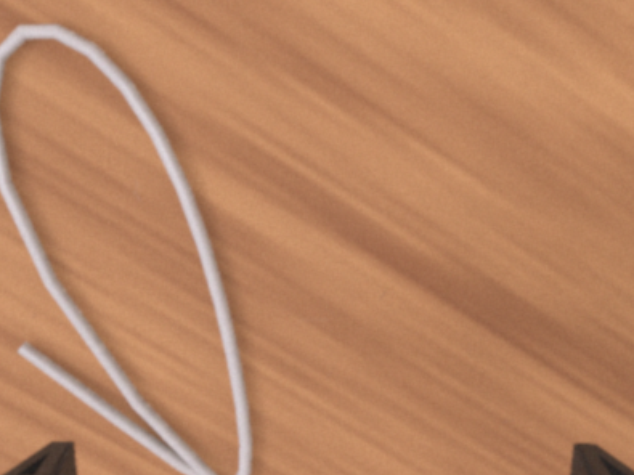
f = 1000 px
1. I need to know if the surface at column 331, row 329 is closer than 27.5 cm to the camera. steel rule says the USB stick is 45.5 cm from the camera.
Yes
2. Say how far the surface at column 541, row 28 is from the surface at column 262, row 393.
10.2 cm
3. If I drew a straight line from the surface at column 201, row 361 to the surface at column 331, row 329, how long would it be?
3.1 cm
